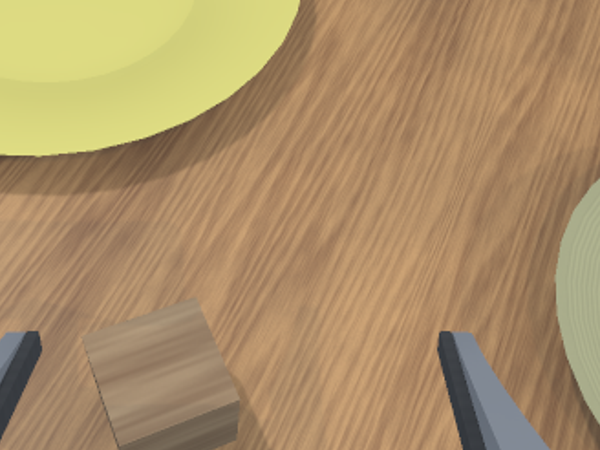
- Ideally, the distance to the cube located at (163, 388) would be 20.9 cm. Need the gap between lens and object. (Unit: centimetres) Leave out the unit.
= 19.8
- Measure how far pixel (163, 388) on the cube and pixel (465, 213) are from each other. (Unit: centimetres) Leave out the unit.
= 12.3
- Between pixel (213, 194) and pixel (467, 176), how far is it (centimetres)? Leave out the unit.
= 8.7
